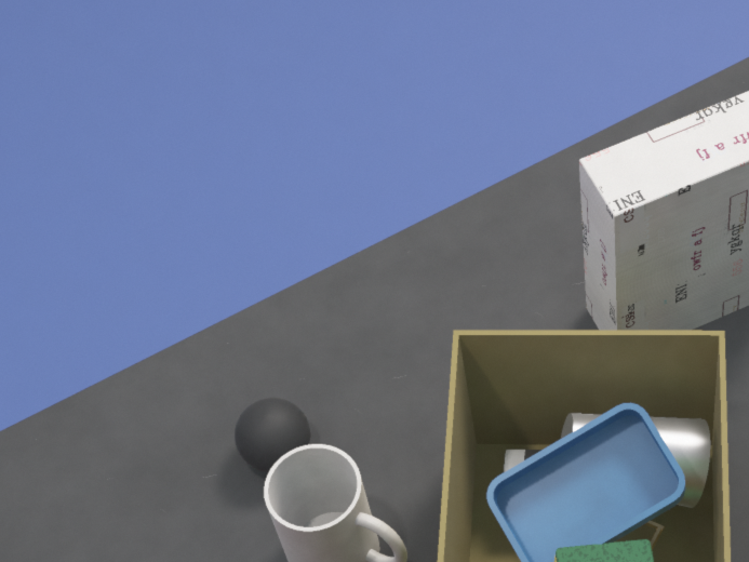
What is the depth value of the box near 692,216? Maybe 1.39 metres.
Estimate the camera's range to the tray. Maybe 1.32 metres.
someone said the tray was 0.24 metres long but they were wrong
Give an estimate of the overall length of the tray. 0.13 metres, roughly.
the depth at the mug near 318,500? That's 1.43 metres.
